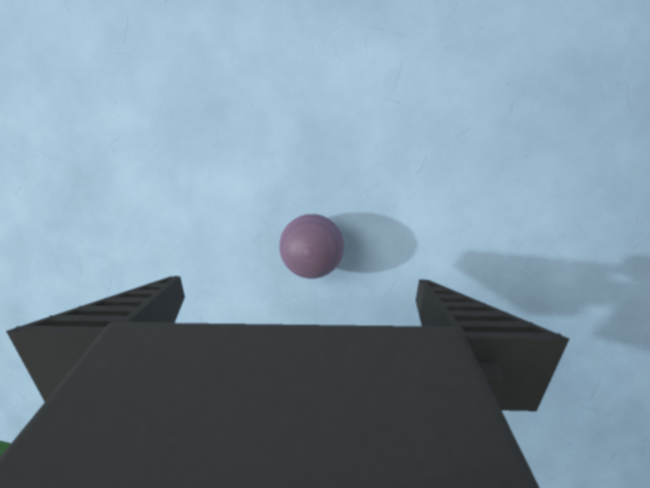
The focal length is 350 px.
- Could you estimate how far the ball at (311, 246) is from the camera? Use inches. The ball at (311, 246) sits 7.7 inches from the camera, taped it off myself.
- 7.7 inches
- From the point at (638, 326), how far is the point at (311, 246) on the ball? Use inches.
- 8.6 inches
